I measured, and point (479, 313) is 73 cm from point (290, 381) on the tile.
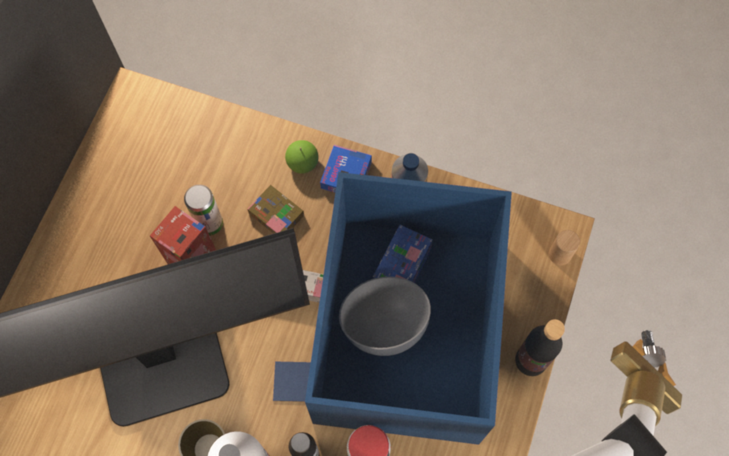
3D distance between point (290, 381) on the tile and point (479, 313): 73 cm
